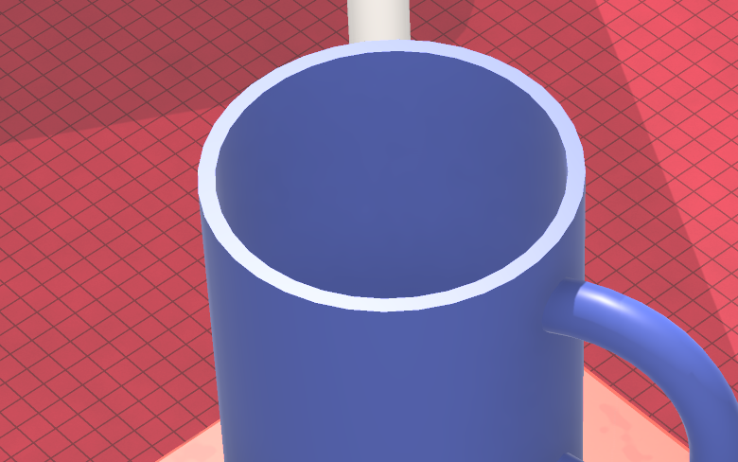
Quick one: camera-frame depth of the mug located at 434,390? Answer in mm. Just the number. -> 618
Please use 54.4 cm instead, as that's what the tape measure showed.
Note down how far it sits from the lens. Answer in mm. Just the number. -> 544
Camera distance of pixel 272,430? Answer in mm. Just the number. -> 560
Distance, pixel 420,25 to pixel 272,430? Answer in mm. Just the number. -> 1140
